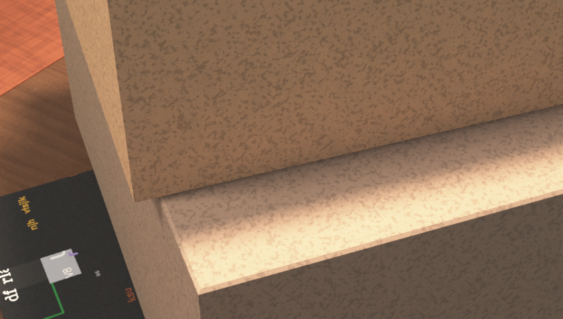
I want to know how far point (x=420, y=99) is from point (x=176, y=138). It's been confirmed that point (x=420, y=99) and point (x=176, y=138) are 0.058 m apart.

Straight line: 0.058 m.

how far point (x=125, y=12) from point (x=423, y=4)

Straight line: 0.064 m.

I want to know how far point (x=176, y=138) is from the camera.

That's 0.209 m.

